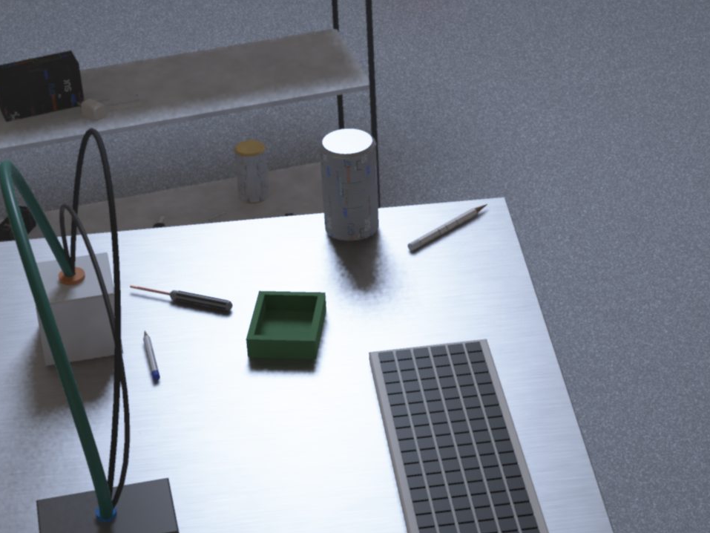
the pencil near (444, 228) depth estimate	2.13 m
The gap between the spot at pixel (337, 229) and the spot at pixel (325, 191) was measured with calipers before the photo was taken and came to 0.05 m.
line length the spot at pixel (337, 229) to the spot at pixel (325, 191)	0.05 m
